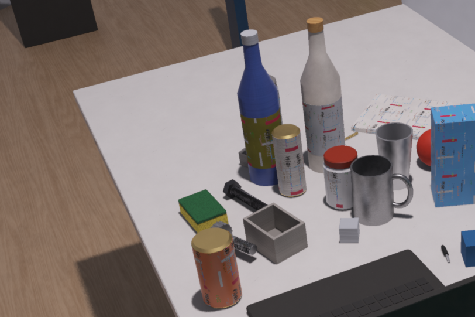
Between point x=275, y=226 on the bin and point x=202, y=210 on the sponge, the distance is 0.14 m.
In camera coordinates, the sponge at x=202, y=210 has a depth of 1.61 m.
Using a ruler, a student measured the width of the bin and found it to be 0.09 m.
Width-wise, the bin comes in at 0.09 m.
